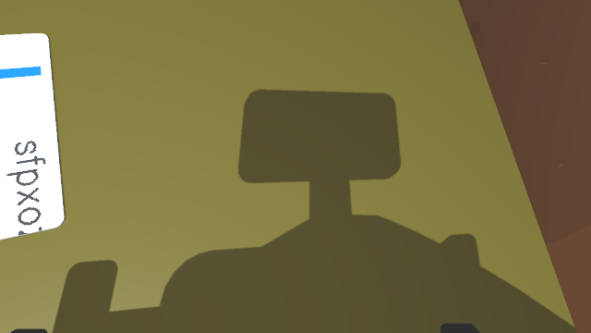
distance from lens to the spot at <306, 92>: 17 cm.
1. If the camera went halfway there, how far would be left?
8.5 cm
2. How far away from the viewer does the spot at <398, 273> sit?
14.4 cm
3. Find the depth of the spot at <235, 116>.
15.6 cm
